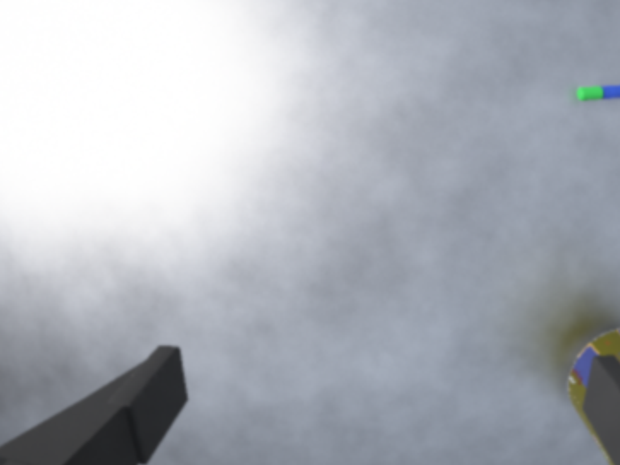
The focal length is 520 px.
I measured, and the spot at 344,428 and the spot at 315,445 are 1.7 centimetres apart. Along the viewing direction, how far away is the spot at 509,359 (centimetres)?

20.2

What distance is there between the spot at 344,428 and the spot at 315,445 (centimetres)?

1.7

